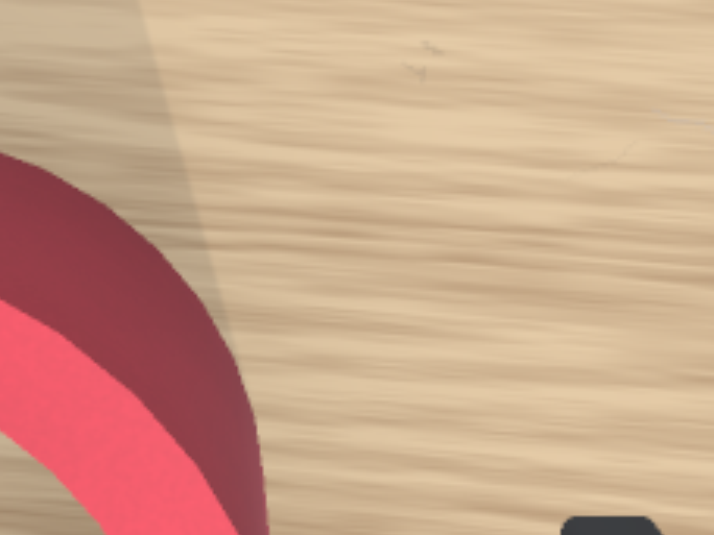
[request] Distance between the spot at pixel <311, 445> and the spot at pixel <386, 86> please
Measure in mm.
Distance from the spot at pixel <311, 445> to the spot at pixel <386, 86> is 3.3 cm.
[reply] The Euclidean distance from the spot at pixel <311, 445> to the spot at pixel <386, 86> measures 33 mm.
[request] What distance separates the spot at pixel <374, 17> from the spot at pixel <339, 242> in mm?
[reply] The distance from the spot at pixel <374, 17> to the spot at pixel <339, 242> is 19 mm.
